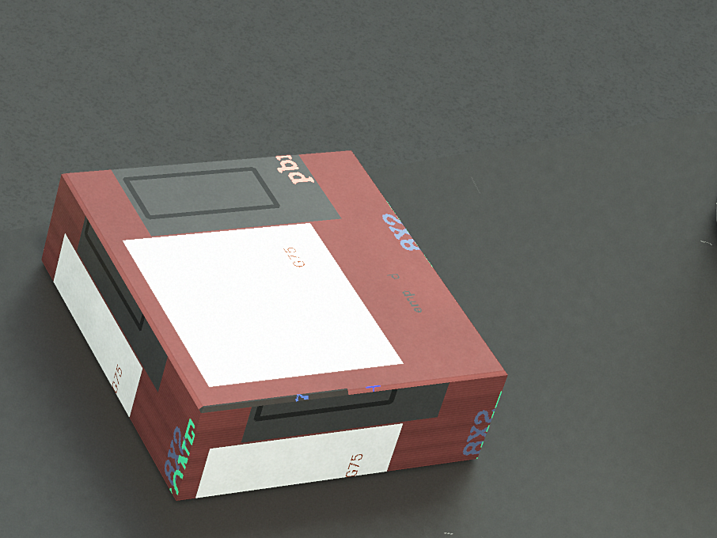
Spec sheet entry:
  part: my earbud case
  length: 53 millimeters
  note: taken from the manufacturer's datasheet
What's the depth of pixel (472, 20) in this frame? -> Measured from the camera, pixel (472, 20) is 2252 millimeters away.
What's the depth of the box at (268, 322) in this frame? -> The box at (268, 322) has a depth from the camera of 642 millimeters.
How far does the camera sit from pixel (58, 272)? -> The camera sees pixel (58, 272) at a depth of 673 millimeters.
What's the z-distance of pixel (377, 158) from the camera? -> Seen from the camera, pixel (377, 158) lies at a depth of 2073 millimeters.
